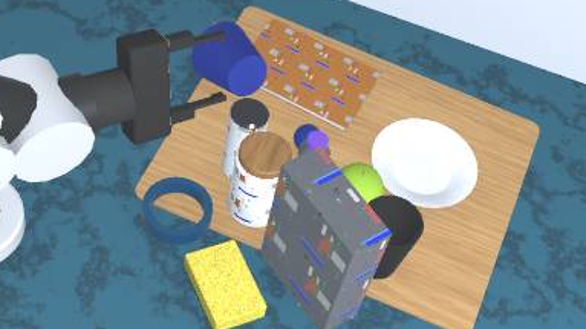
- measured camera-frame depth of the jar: 1.4 m.
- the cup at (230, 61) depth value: 1.42 m.
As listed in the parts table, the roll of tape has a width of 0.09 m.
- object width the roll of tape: 0.09 m.
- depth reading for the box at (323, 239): 1.24 m.
